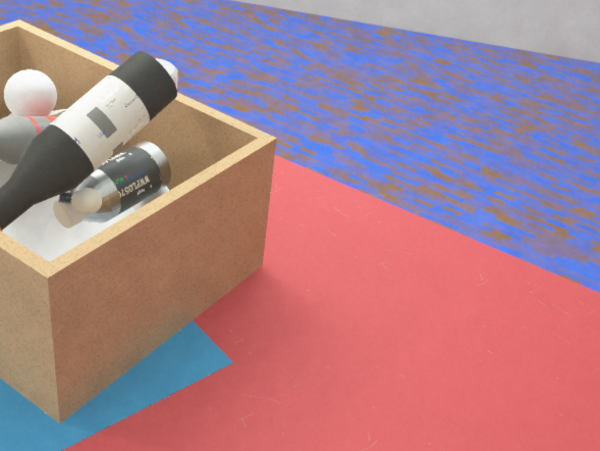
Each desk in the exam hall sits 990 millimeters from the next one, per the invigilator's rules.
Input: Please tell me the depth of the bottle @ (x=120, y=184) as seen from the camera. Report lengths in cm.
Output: 80.5 cm
